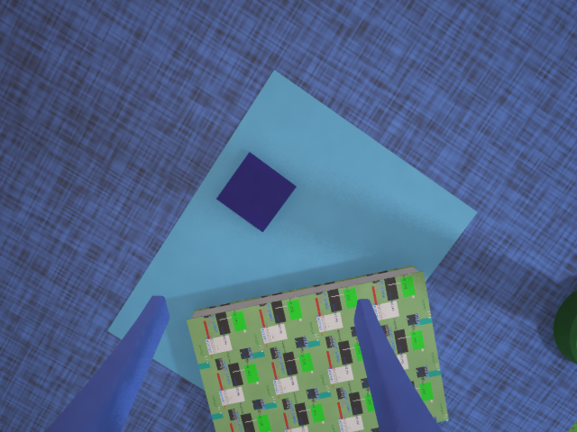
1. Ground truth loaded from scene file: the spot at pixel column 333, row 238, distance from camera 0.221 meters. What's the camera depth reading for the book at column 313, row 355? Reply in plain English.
Seen from the camera, the book at column 313, row 355 lies at a depth of 0.214 meters.
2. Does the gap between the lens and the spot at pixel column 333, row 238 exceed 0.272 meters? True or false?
False
